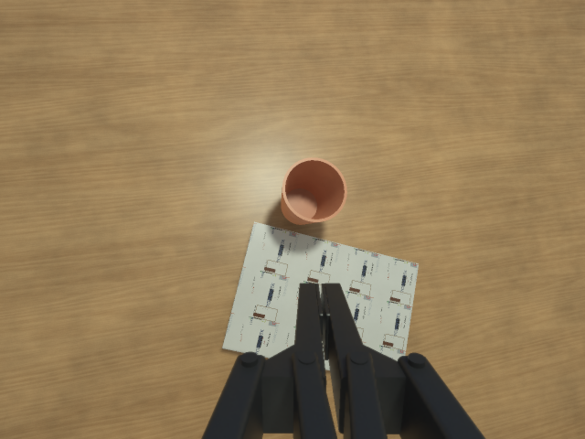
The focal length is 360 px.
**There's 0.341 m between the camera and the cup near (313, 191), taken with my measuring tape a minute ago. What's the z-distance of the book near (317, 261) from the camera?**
Depth: 0.329 m.

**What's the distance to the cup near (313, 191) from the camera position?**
It's 0.341 m, as stated.

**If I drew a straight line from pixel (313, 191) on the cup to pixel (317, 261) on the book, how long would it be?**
0.065 m

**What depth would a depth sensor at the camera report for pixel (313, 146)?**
0.357 m from the camera.

